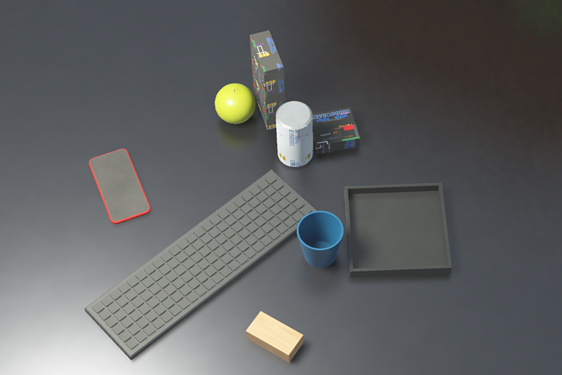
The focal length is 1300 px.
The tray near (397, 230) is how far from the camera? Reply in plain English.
Its depth is about 2.34 m.
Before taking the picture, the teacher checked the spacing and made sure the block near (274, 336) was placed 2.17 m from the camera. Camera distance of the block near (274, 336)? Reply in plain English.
It's 2.17 m away.
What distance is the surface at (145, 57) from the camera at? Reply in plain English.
2.56 m from the camera.
